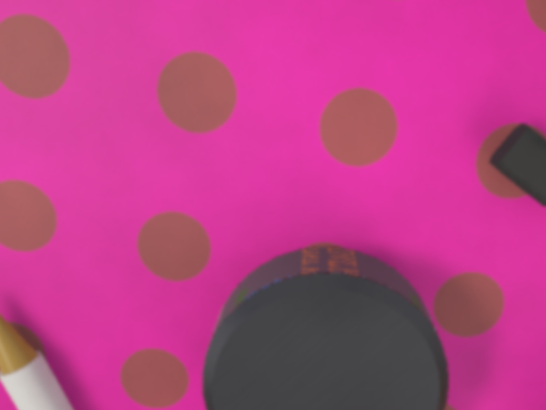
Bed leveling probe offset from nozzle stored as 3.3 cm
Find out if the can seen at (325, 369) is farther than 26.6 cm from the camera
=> nope
